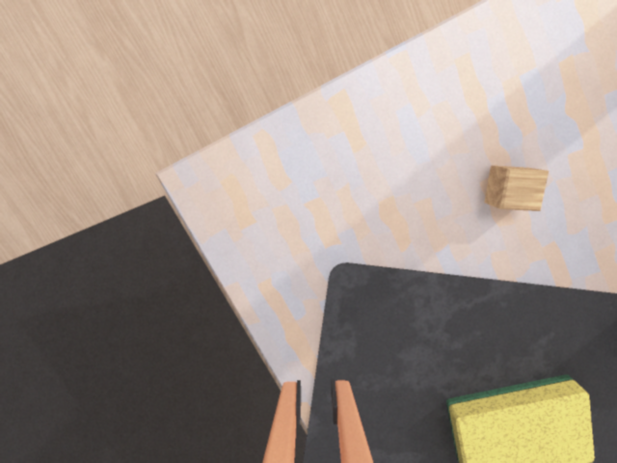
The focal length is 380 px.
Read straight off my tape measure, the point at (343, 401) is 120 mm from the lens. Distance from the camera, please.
120 mm

